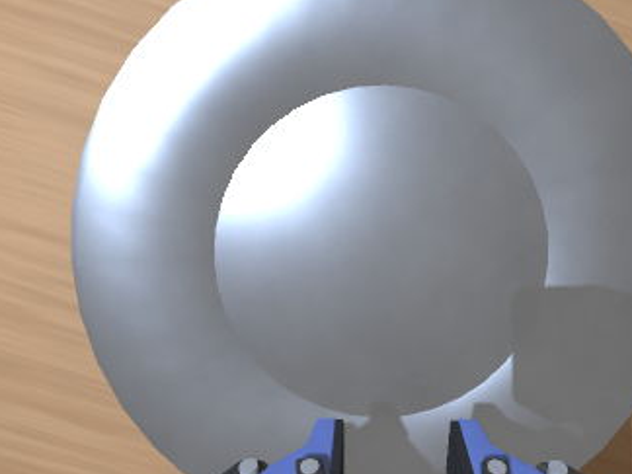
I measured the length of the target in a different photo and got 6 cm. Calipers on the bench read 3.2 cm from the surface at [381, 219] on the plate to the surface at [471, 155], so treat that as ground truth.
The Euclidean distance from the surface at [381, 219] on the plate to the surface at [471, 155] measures 3.2 cm.
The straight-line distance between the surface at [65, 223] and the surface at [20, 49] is 5 cm.
